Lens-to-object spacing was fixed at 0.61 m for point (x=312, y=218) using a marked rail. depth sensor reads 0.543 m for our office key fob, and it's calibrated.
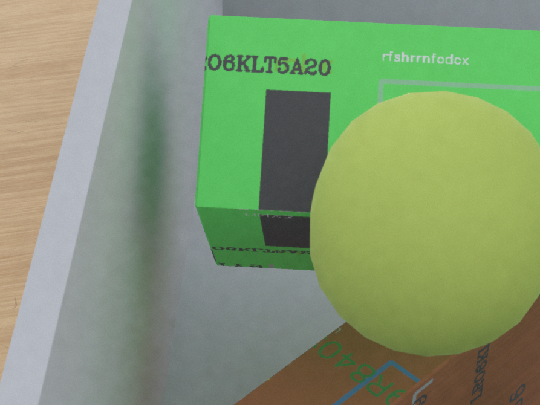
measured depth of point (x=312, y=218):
0.61 m.
